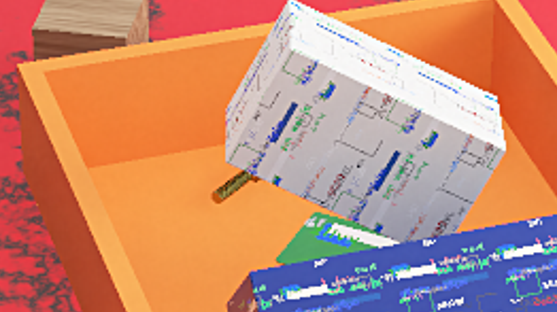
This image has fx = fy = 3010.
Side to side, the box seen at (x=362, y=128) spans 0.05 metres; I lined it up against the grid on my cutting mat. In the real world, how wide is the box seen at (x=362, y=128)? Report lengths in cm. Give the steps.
Physical size = 5.0 cm (given)
So the width is 5.0 cm.
